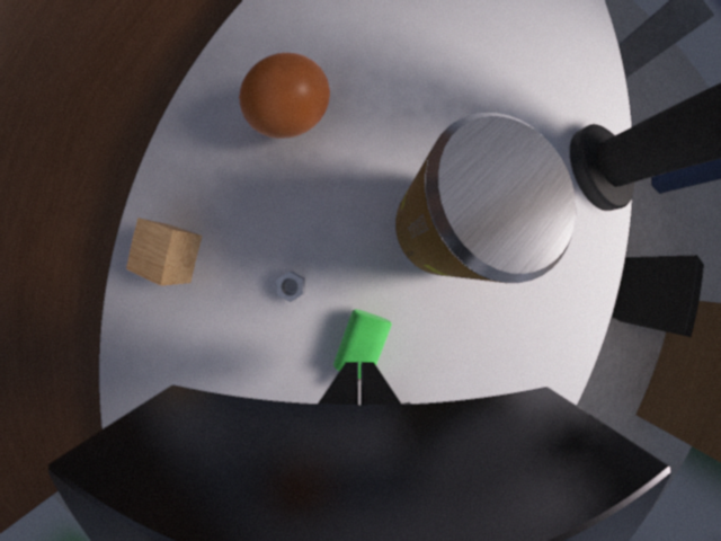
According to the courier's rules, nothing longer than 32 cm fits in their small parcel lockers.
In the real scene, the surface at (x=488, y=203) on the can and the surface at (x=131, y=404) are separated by 36 cm, point to point.
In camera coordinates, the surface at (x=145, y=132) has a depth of 39 cm.
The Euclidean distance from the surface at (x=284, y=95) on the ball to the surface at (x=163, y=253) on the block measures 14 cm.
